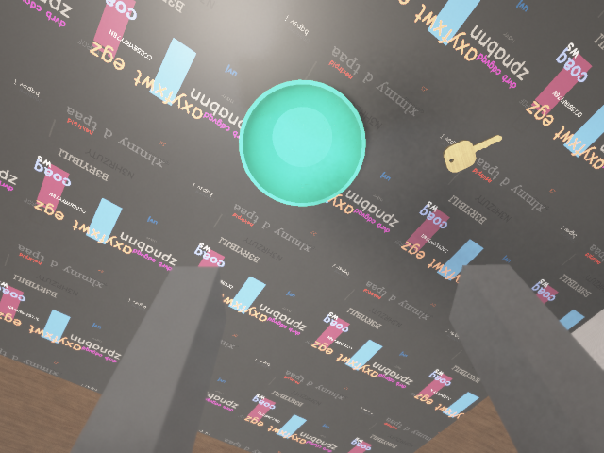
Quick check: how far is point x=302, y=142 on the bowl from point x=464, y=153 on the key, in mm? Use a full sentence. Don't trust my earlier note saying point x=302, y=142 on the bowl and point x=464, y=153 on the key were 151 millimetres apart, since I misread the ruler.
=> The segment joining point x=302, y=142 on the bowl and point x=464, y=153 on the key has a length of 148 millimetres.
